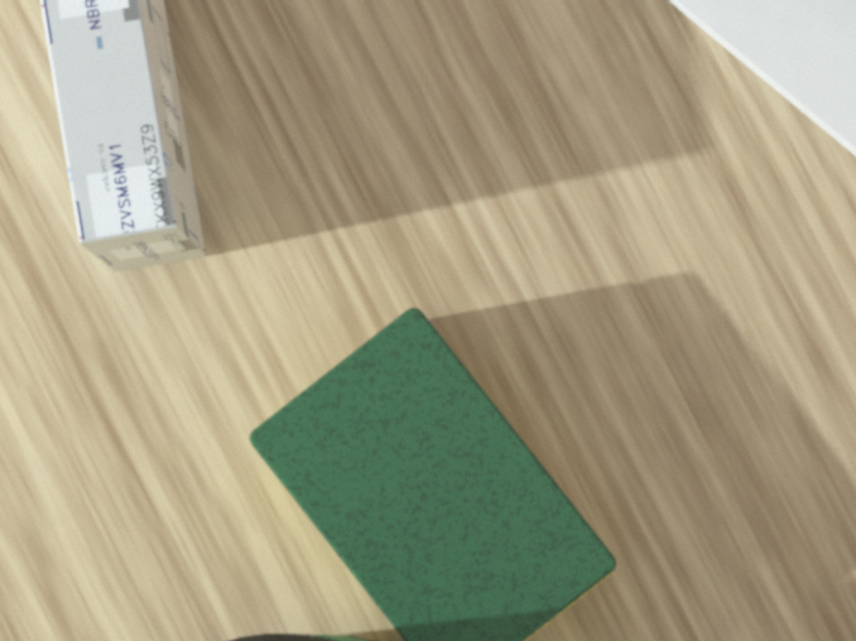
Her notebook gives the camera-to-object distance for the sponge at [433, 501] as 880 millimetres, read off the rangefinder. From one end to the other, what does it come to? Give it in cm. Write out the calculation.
Distance from the camera = 88.0 cm, as given
Opposite edges: (330, 369), (536, 633)
Size in pixels = sqrt((536 - 330)**2 + (633 - 369)**2) = 335 px
Focal length ~ 3050 px
Real size = distance from the camera * size in pixels / focal length = 88.0 * 335 / 3050 = 9.7 cm
